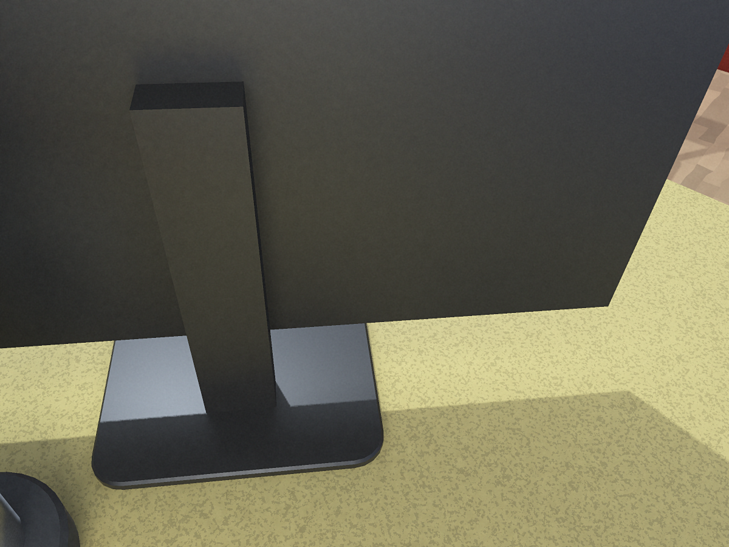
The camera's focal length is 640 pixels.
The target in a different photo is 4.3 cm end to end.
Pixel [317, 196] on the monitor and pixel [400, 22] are 11.8 cm apart.
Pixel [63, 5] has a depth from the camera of 30.2 cm.
